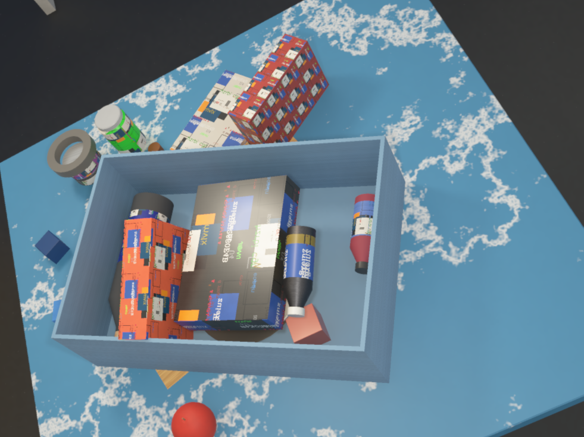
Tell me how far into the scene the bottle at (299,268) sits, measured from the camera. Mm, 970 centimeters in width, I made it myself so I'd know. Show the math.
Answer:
970 centimeters can't be right, so I'll go by the picture.
True size: about 5.1 cm
Endpoints: (284, 270), (313, 272)
Apparent size = sqrt((313 - 284)^2 + (272 - 270)^2) = 29 px
Focal length: about 830 px
Depth = focal length * true size / apparent size = 830 * 5.1 / 29 = 146.0 cm
